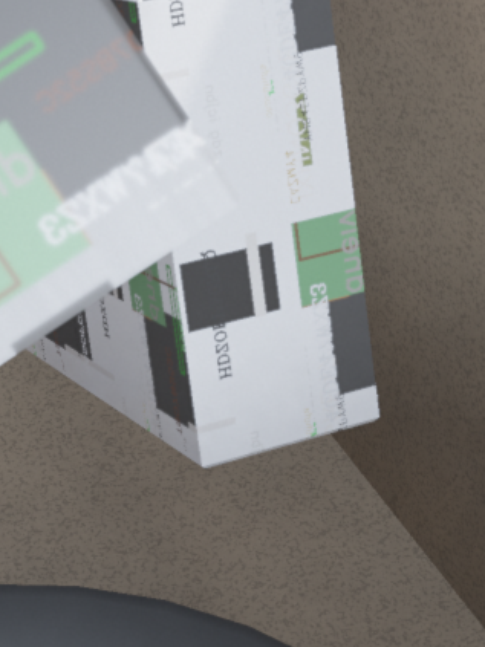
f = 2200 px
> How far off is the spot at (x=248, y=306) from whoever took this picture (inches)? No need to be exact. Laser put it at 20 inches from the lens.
Depth: 20 inches.
